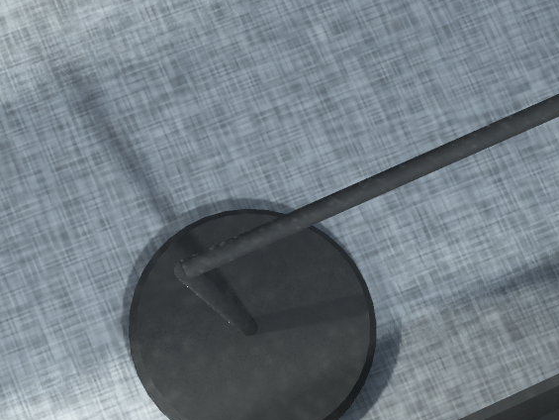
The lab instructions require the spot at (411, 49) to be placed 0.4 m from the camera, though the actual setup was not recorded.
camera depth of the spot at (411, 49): 1.54 m
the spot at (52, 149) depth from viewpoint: 1.49 m
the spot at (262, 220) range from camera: 1.47 m
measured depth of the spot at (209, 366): 1.44 m
